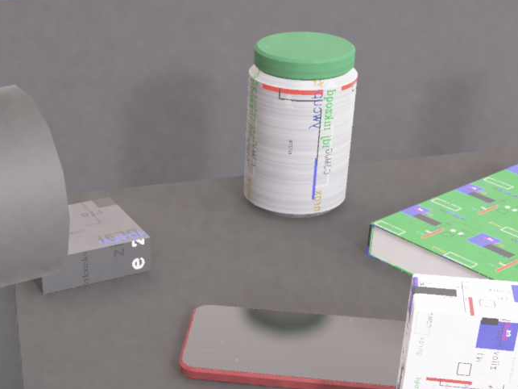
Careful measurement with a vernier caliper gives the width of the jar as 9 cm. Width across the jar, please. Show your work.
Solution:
Physical span ~ 9.0 cm (given)
No estimate is needed, so the answer is 9.0 cm.
